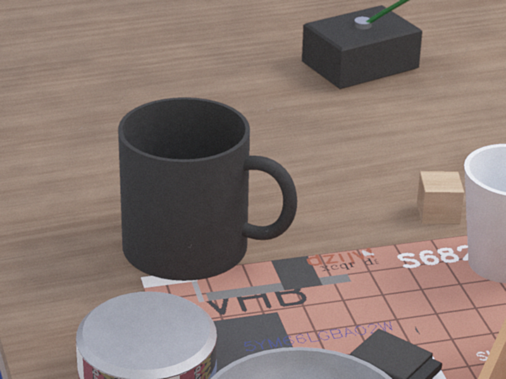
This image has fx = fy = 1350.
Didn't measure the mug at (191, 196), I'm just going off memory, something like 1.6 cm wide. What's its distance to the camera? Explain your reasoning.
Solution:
True span ~ 11.8 cm
Opposite edges: (120, 191), (294, 185)
Span in pixels = sqrt((294 - 120)**2 + (191 - 185)**2) = 174 px
Distance = focal length * true span / span in pixels = 1350 * 11.8 / 174 = 91.6 cm
